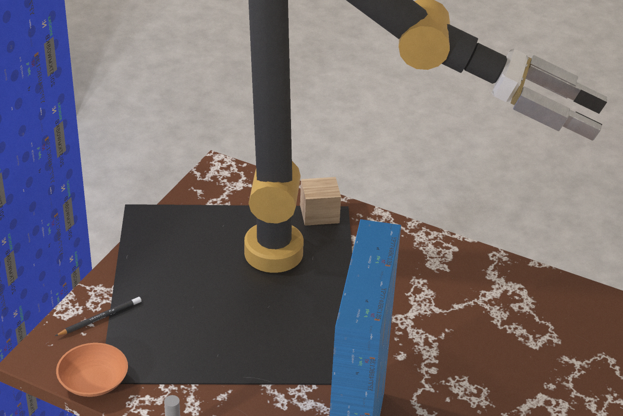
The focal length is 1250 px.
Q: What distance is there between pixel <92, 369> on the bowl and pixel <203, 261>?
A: approximately 0.28 m
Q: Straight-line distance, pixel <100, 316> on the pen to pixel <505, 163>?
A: approximately 2.07 m
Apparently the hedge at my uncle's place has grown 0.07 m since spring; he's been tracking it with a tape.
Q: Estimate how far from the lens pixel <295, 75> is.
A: approximately 4.03 m
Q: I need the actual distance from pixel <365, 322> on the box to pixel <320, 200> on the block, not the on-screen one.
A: approximately 0.6 m
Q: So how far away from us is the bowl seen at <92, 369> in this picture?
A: approximately 1.77 m
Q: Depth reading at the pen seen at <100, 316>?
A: approximately 1.85 m
